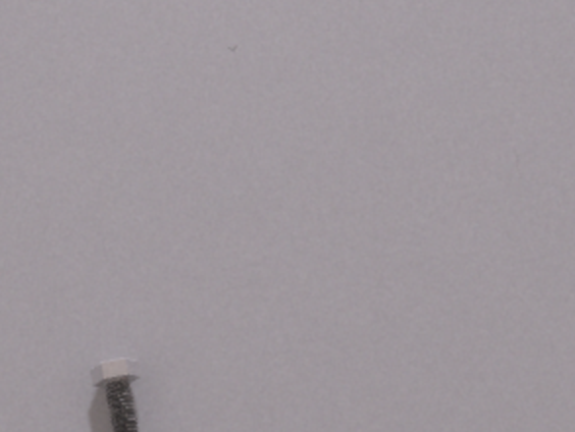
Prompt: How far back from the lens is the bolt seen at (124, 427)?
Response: 0.249 m

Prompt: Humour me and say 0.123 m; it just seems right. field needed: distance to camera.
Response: 0.249 m

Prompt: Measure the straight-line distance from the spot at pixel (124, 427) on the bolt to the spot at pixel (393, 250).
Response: 0.076 m

